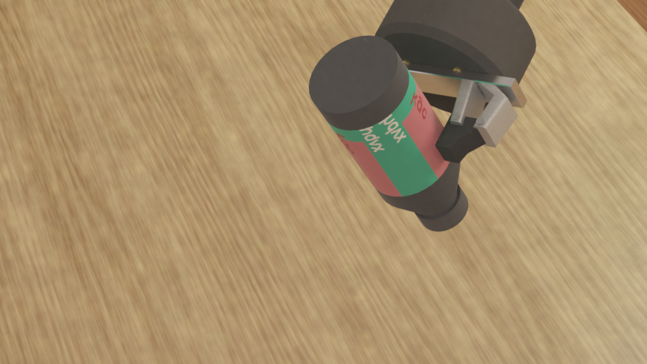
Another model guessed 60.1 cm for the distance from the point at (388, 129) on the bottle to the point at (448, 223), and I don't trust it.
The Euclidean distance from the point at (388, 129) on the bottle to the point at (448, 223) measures 10.2 cm.
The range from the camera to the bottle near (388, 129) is 74.5 cm.
